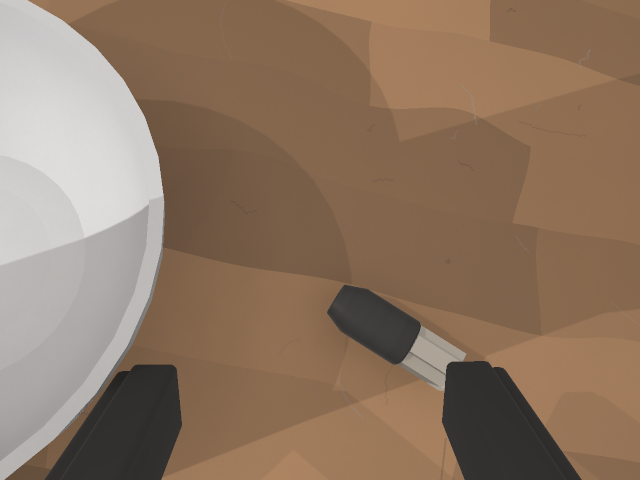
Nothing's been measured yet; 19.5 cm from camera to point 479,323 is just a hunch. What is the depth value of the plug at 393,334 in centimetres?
~13.2 cm
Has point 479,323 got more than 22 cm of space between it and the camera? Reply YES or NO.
NO
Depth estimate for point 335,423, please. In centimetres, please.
~13.6 cm
